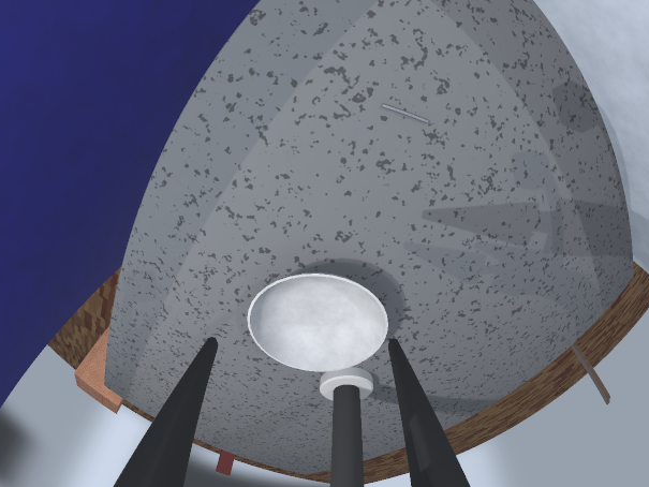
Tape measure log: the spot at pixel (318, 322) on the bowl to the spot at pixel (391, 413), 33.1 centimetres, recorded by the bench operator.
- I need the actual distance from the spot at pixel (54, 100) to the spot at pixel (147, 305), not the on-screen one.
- Straight line: 36.8 centimetres.
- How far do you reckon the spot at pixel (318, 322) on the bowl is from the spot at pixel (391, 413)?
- Straight line: 33.1 centimetres.
